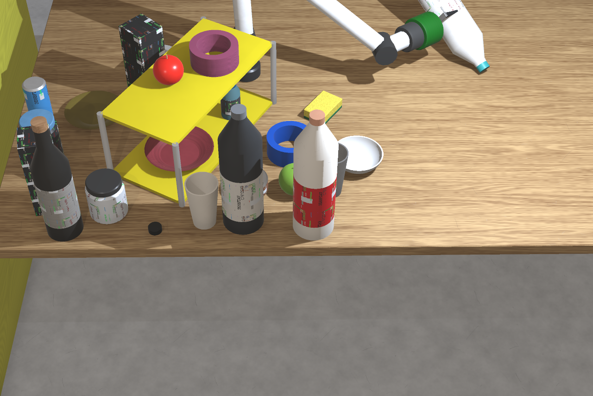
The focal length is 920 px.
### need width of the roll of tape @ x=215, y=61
0.11 m.

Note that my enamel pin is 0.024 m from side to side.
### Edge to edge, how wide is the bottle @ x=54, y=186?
0.07 m.

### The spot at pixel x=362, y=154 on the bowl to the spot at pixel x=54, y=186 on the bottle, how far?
0.7 m.

